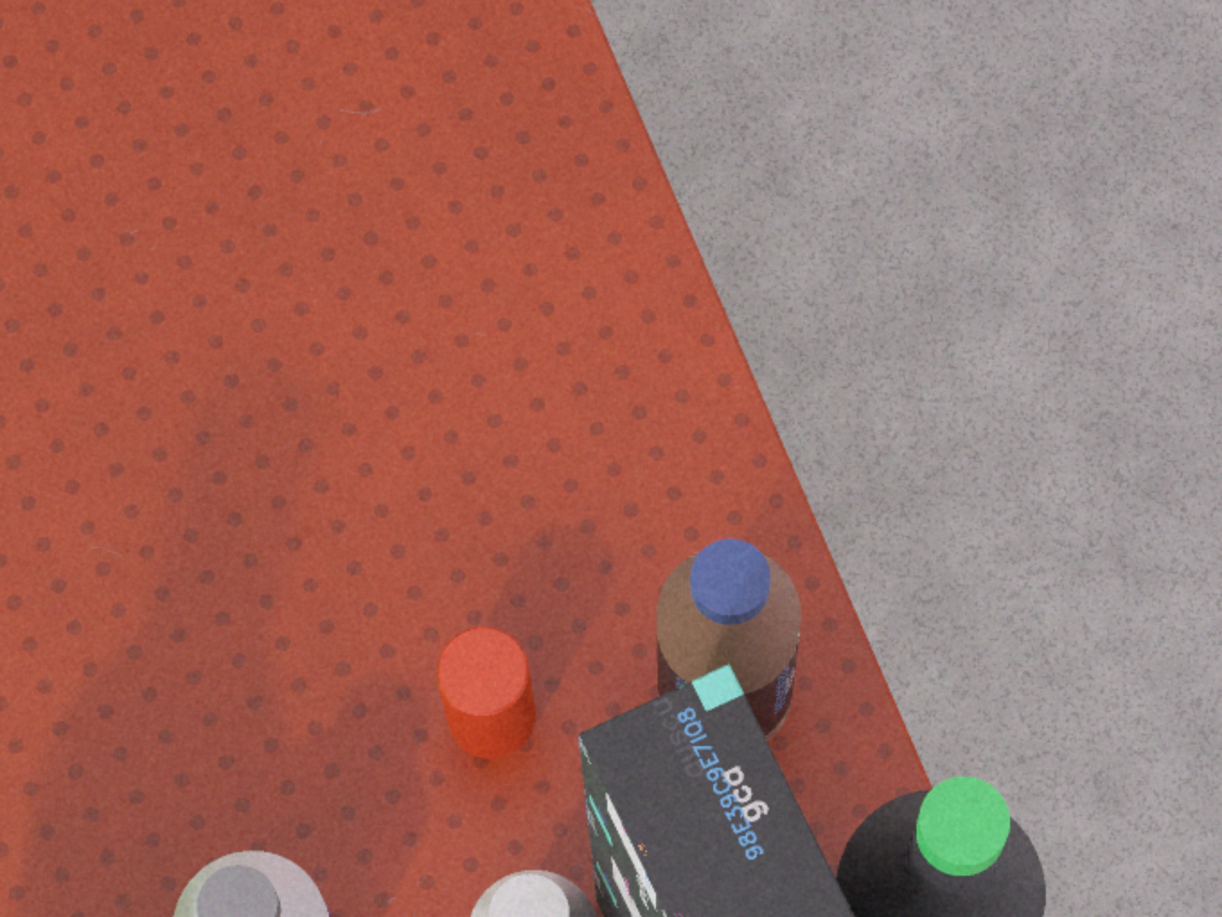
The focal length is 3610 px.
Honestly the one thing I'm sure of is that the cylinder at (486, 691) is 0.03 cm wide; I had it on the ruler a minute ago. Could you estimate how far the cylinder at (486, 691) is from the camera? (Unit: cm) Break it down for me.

0.03 cm can't be right, so I'll go by the picture.
Physical size ≈ 3.5 cm
Endpoints: (445, 702), (530, 681)
Size in pixels = √((530 - 445)² + (702 - 681)²) = 88 px
Depth = focal length · physical size / size in pixels = 3610 · 3.5 / 88 = 143.6 cm
